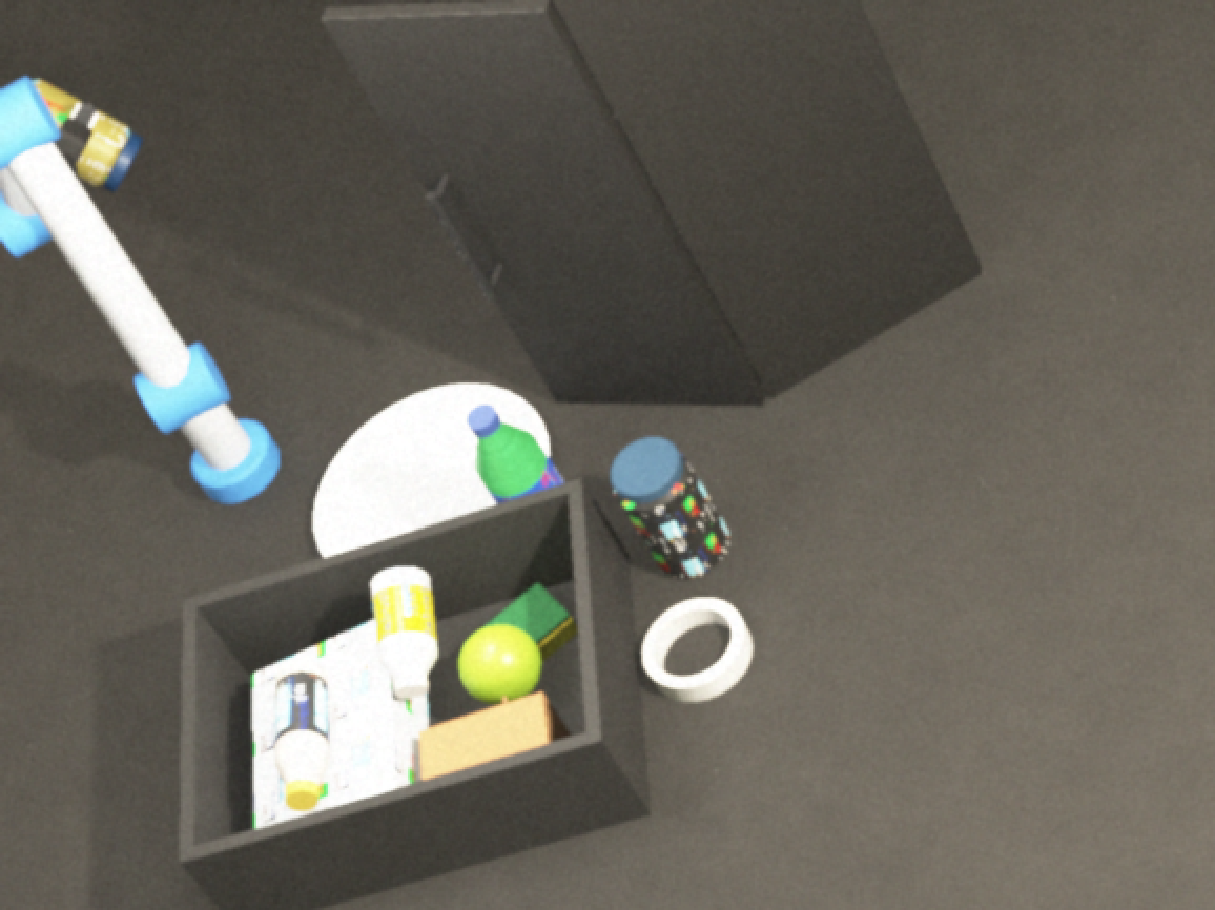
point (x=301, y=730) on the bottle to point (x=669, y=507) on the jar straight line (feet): 1.3
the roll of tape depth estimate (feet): 11.1
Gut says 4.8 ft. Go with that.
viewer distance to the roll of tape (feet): 11.1
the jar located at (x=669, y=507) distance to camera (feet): 11.1
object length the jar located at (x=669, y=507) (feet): 0.5
